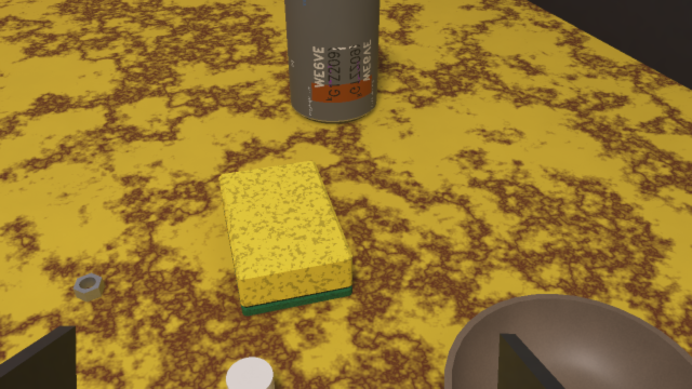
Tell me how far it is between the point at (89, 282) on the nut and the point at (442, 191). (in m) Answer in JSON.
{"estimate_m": 0.21}
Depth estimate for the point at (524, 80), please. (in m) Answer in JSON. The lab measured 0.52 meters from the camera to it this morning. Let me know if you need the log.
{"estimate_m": 0.52}
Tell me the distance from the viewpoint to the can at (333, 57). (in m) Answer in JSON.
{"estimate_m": 0.43}
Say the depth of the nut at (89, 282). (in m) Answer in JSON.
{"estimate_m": 0.33}
